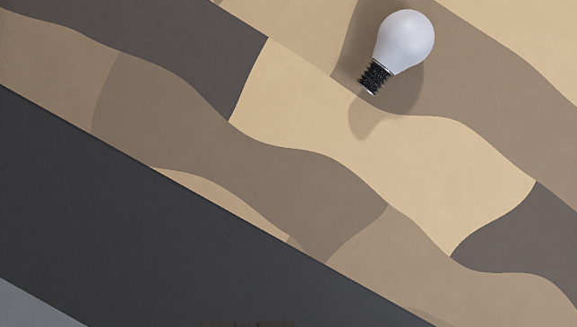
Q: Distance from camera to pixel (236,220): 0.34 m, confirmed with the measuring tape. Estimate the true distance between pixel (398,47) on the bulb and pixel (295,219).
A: 0.123 m
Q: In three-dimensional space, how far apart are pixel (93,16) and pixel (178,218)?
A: 0.13 m
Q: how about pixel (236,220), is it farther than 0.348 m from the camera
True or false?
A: False
